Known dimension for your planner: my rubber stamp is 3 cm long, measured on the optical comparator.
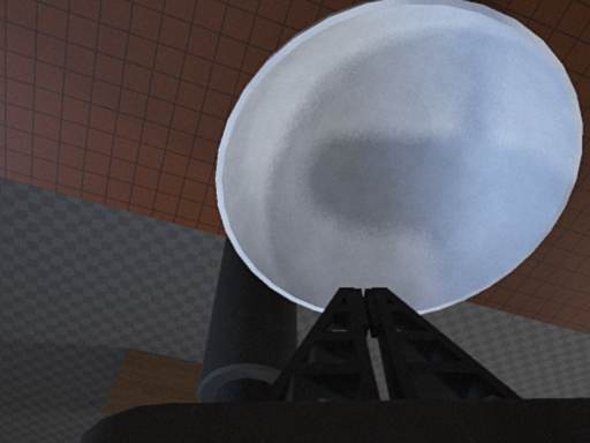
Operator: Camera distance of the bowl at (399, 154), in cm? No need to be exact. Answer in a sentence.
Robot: The depth of the bowl at (399, 154) is 29 cm.
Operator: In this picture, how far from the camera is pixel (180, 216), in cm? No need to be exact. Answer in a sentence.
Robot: In camera coordinates, pixel (180, 216) has a depth of 31 cm.
